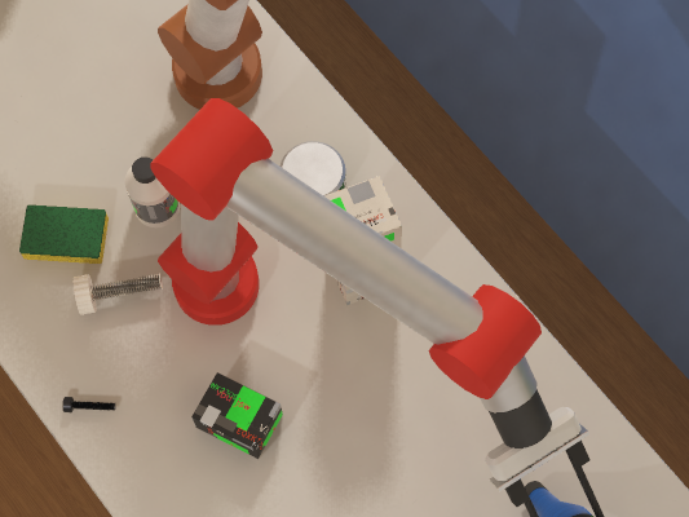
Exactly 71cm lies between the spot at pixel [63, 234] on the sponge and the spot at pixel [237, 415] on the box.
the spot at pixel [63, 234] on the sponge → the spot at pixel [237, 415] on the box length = 71cm
